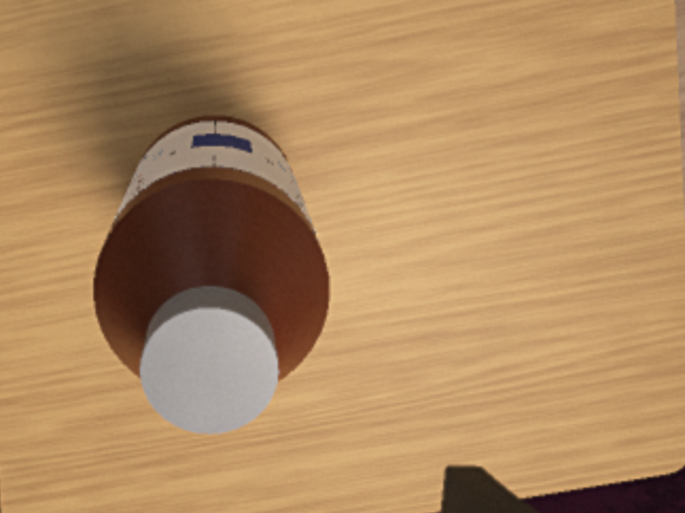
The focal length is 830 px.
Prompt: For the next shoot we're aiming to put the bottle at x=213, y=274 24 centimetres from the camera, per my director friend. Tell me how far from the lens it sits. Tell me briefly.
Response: 19.2 centimetres, roughly.

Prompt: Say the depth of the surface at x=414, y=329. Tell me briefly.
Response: Around 35.1 centimetres.

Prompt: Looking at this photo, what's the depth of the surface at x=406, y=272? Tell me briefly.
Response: Somewhere near 34.2 centimetres.

